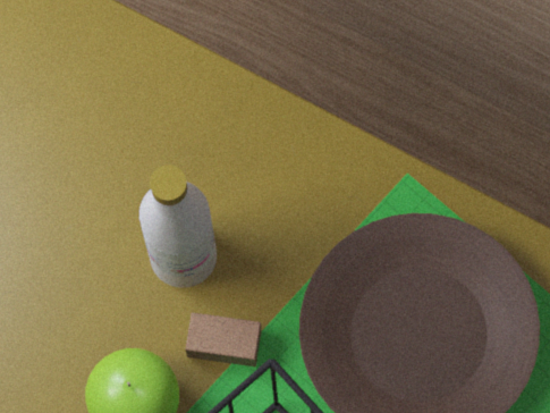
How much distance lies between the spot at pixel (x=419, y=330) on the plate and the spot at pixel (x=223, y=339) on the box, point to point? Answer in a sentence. The segment joining the spot at pixel (x=419, y=330) on the plate and the spot at pixel (x=223, y=339) on the box has a length of 0.18 meters.
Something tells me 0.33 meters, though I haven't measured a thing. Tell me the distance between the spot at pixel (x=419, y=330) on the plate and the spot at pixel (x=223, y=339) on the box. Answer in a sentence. The Euclidean distance from the spot at pixel (x=419, y=330) on the plate to the spot at pixel (x=223, y=339) on the box measures 0.18 meters.
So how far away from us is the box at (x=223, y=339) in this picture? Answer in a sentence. The camera is separated from the box at (x=223, y=339) by 2.5 meters.
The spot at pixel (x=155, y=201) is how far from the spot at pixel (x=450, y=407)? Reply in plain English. Straight-line distance, the spot at pixel (x=450, y=407) to the spot at pixel (x=155, y=201): 0.34 meters.
